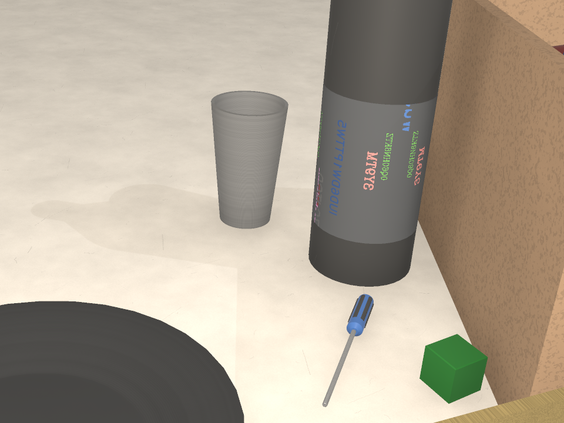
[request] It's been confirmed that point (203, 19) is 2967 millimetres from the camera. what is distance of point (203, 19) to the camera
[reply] 2967 millimetres.
